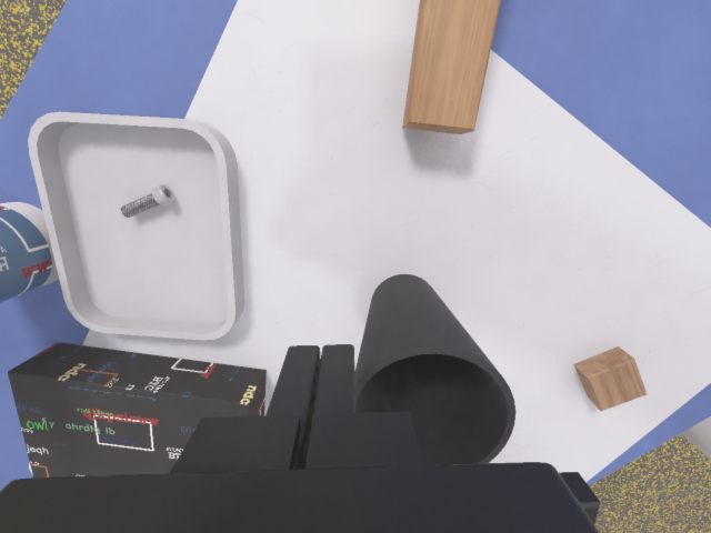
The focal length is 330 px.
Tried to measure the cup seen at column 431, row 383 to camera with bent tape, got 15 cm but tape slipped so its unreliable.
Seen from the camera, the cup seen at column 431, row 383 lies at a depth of 19 cm.
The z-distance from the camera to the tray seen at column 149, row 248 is 22.9 cm.
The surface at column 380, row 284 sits 23 cm from the camera.
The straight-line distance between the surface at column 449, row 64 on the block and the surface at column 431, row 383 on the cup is 16.9 cm.
